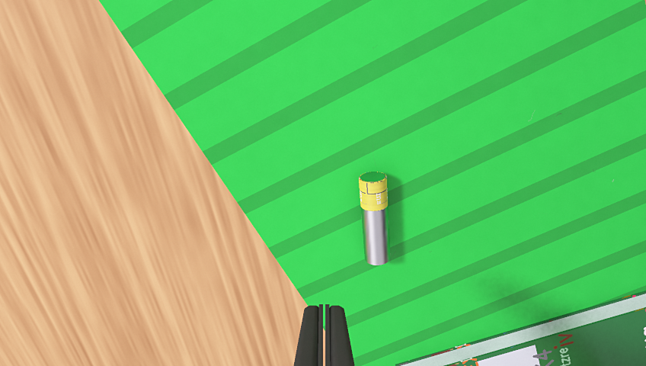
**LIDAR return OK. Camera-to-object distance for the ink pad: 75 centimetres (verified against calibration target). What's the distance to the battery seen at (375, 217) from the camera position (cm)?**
roughly 23 centimetres

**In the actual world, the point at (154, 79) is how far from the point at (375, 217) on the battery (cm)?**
roughly 13 centimetres

